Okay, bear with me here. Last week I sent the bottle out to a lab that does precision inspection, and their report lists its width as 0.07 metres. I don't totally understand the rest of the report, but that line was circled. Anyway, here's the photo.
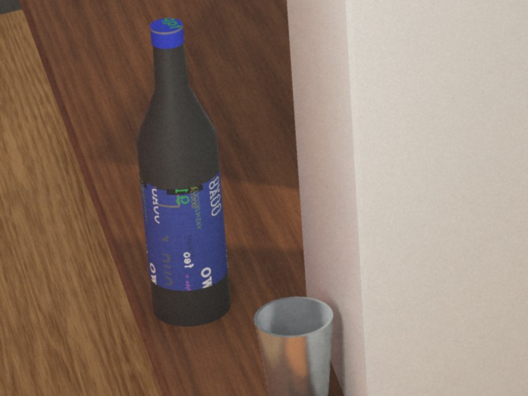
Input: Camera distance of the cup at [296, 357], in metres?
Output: That's 2.42 metres.
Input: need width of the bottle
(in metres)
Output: 0.07 metres wide.
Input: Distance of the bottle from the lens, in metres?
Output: The camera is 2.55 metres from the bottle.
